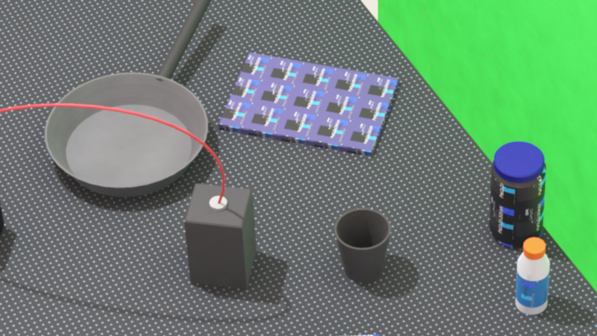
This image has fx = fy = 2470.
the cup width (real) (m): 0.07
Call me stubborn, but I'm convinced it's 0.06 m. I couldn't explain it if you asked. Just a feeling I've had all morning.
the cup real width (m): 0.07
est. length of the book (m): 0.24
